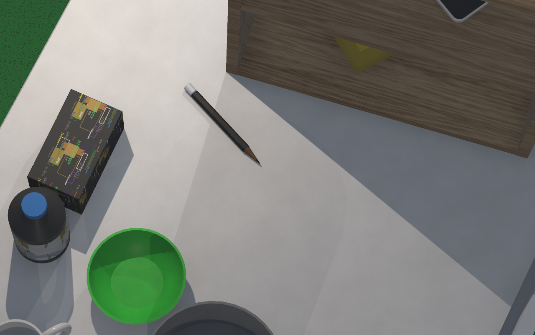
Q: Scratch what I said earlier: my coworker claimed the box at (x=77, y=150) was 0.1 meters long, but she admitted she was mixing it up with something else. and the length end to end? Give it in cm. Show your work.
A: Distance from the camera ≈ 281.4 cm
Edge pixels: (55, 193), (100, 102)
Size in the image = sqrt((100 - 55)^2 + (193 - 102)^2) = 102 px
Focal length ≈ 2290 px
Real size = distance from the camera * size in the image / focal length = 281.4 * 102 / 2290 = 12.5 cm
